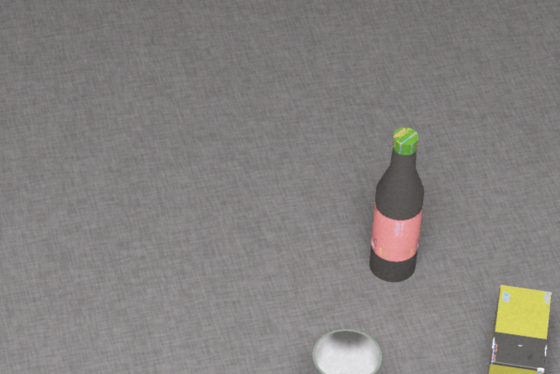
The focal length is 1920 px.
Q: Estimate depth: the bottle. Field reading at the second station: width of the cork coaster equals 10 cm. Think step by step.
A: Real span ≈ 5.7 cm
Endpoints: (375, 202), (421, 207)
Span in the image = √((421 − 375)² + (207 − 202)²) = 46 px
Distance from the camera = focal length × real span / span in the image = 1920 × 5.7 / 46 = 237.9 cm
